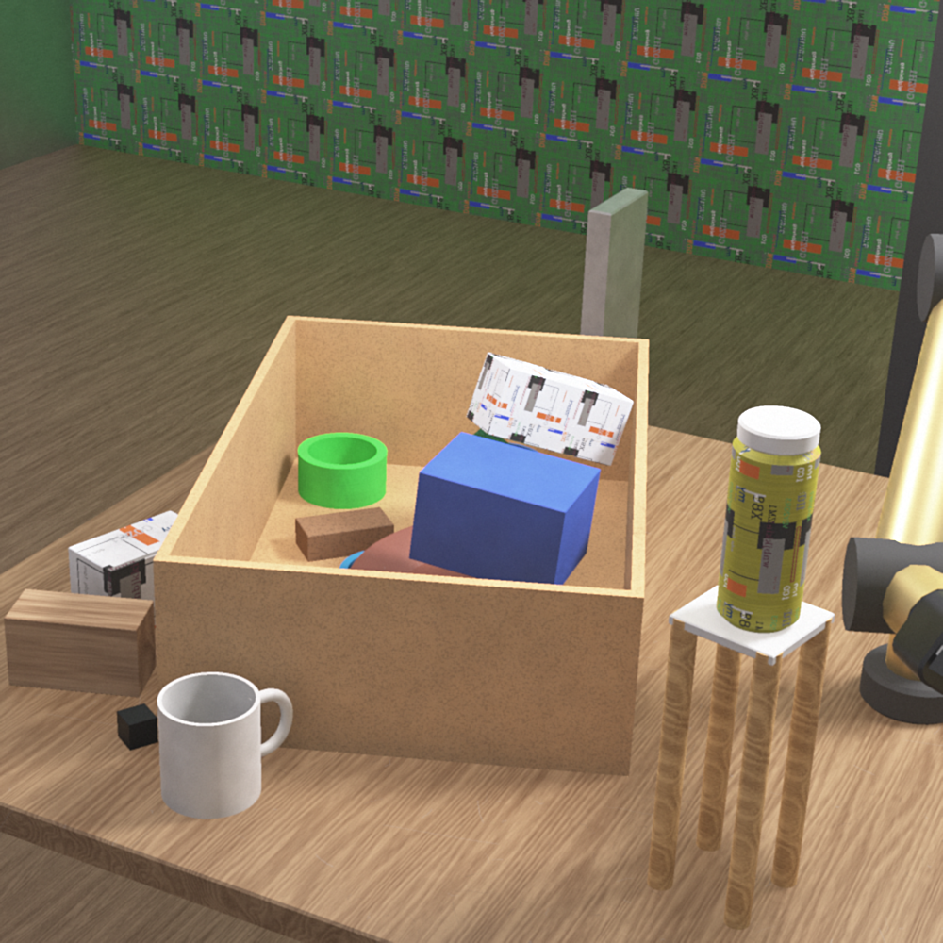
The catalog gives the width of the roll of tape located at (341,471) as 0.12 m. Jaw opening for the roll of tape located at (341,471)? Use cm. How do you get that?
True span = 12.0 cm, as given
No estimate is needed, so the answer is 12.0 cm.
